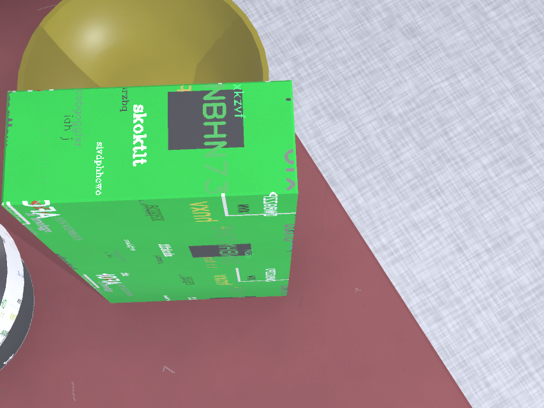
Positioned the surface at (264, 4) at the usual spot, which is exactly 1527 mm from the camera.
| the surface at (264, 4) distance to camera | 1527 mm |
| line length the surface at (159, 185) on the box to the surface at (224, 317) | 181 mm |
